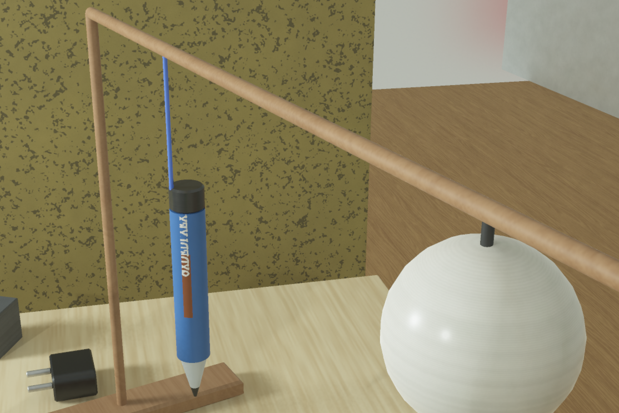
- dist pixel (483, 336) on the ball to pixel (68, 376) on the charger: 17.3 inches
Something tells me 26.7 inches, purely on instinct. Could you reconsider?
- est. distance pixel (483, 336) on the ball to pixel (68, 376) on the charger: 17.3 inches
